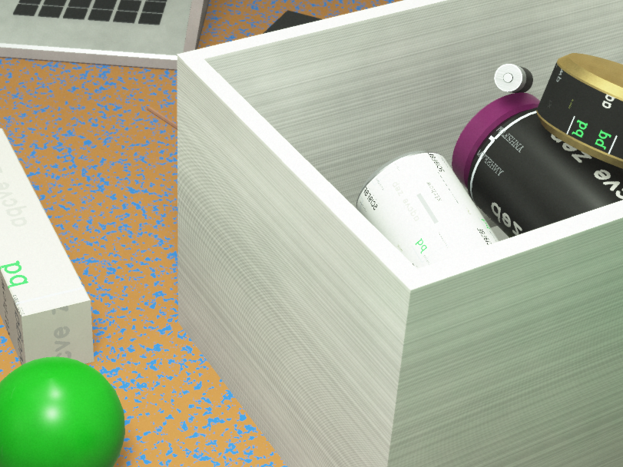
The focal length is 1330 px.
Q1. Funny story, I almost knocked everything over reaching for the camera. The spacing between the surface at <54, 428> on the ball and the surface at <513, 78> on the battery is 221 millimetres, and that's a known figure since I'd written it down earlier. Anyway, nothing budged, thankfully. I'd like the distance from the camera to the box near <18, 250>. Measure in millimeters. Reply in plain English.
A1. 550 millimetres from the camera.

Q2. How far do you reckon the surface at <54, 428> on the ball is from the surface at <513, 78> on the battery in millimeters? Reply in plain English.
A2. I'll go with the given 221 millimetres.

